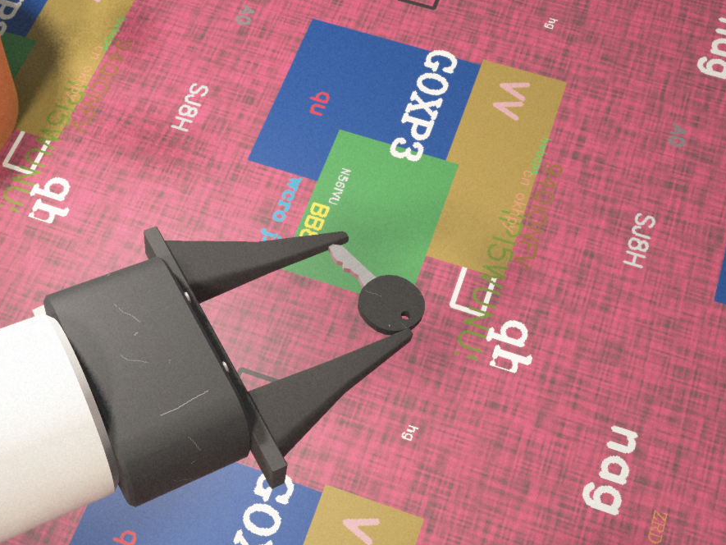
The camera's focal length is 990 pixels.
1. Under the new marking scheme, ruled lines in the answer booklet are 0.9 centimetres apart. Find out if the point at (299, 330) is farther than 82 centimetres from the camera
Nope.
